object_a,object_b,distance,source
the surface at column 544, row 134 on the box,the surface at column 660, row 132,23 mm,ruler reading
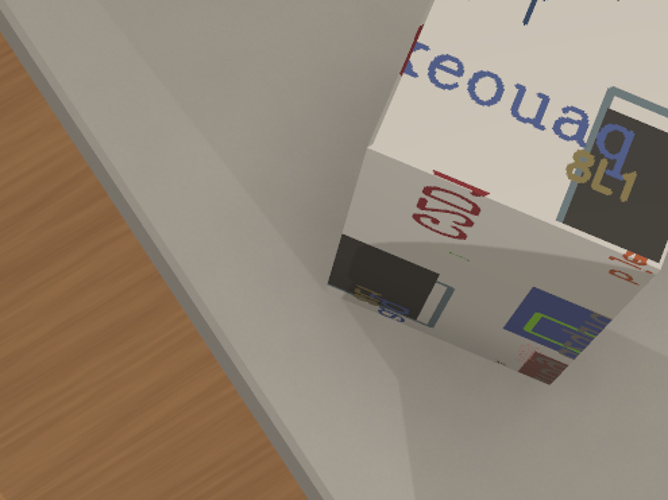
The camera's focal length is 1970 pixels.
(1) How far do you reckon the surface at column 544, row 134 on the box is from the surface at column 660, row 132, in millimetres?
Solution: 23 mm
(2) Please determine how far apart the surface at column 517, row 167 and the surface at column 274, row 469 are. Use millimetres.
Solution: 899 mm
